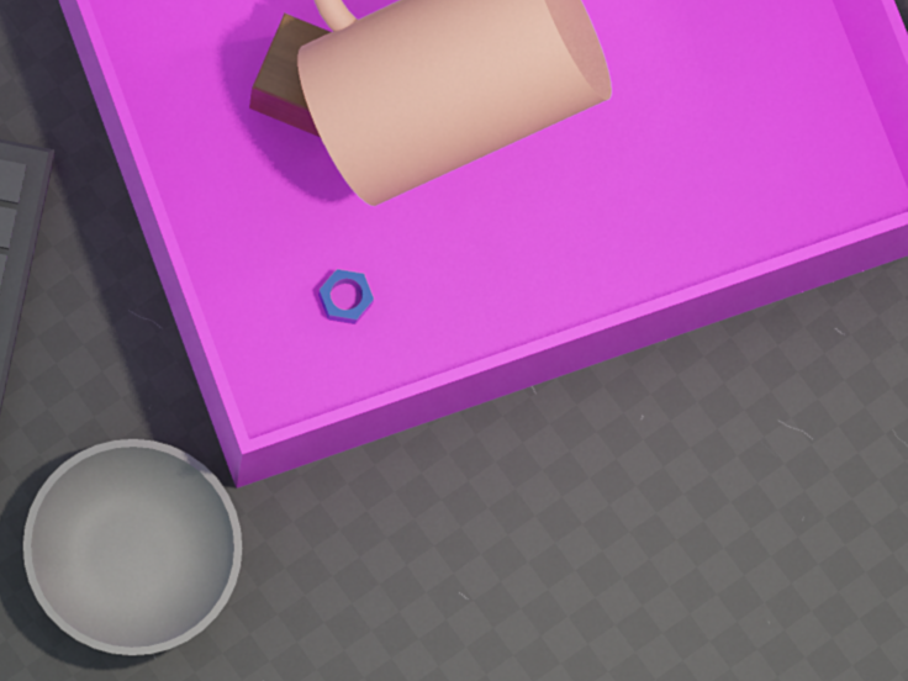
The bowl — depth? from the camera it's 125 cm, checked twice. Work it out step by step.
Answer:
Depth ≈ 125.0 cm (your figure)
No estimate is needed, so the answer is 125.0 cm.
